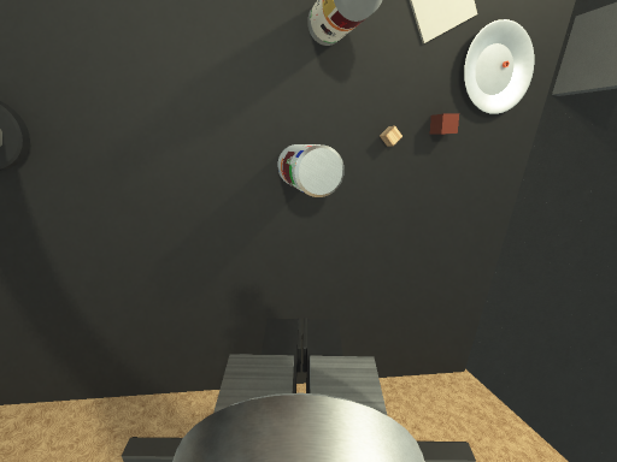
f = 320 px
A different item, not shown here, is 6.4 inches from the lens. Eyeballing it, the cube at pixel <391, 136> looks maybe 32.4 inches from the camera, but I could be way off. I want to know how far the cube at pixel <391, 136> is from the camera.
About 20.5 inches
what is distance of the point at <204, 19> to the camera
About 16.8 inches
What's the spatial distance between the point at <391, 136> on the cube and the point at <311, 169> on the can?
About 7.7 inches
